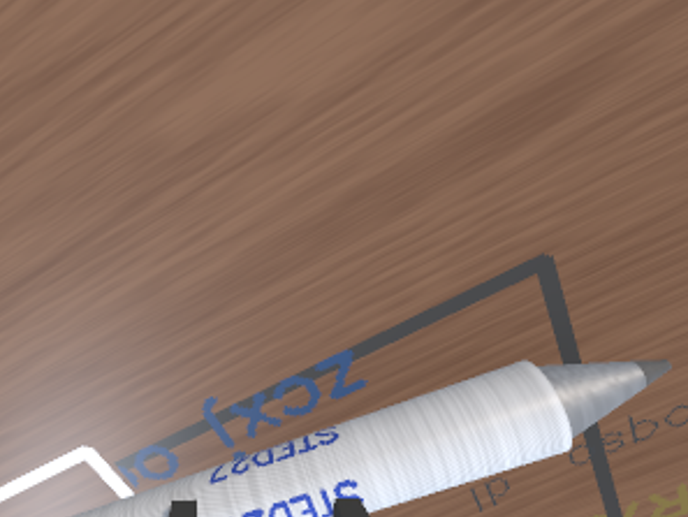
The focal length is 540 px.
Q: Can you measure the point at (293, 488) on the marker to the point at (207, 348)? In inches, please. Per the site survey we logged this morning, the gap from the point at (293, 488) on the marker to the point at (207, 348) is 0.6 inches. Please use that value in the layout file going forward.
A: 0.6 inches
